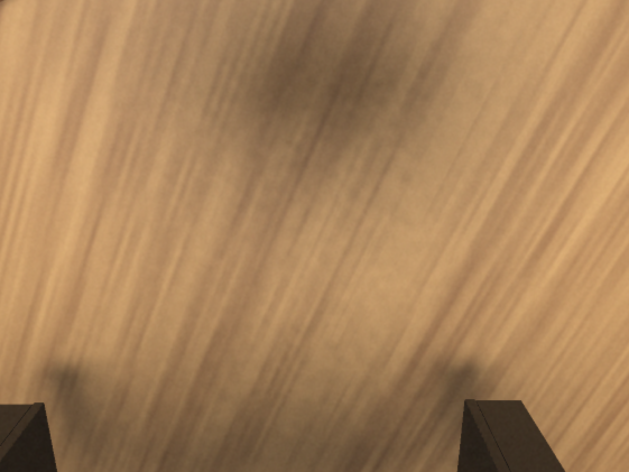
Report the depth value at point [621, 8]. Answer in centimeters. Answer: 10.2 cm.
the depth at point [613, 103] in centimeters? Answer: 10.7 cm.
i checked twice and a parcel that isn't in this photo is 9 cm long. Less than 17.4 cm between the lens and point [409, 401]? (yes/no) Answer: Yes.
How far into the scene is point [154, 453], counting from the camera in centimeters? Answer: 13.3 cm.
